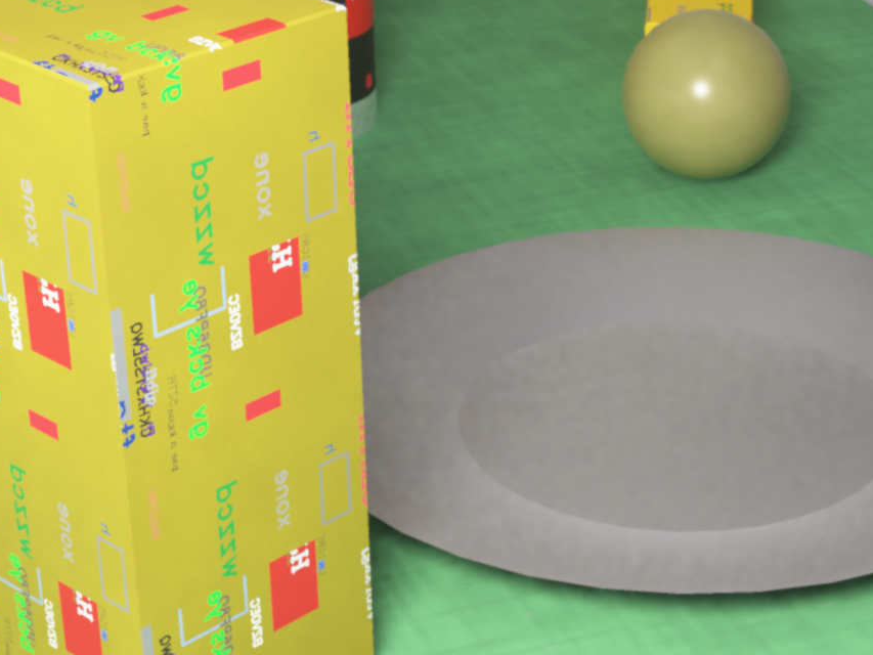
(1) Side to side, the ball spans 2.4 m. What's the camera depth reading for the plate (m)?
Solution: around 0.768 m
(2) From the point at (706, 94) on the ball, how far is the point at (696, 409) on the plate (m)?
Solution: around 0.181 m
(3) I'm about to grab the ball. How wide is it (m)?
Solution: It looks closer to 0.065 m, so I'd double-check that 2.4 m.
